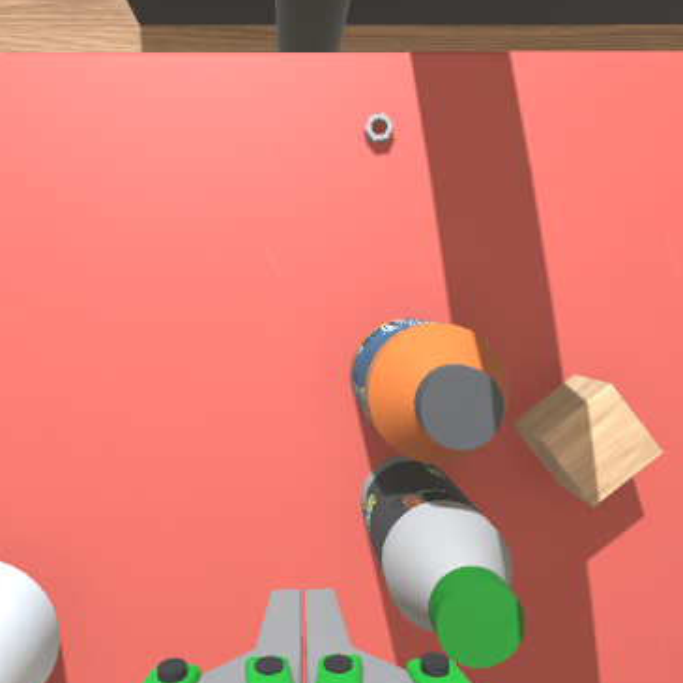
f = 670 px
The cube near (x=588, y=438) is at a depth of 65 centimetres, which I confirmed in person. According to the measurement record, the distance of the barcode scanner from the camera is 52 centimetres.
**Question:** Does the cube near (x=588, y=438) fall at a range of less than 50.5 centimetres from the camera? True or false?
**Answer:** False

